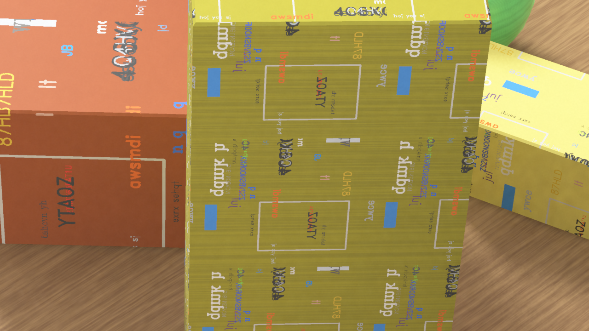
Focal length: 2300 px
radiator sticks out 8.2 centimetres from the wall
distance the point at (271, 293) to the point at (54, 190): 10.6 centimetres
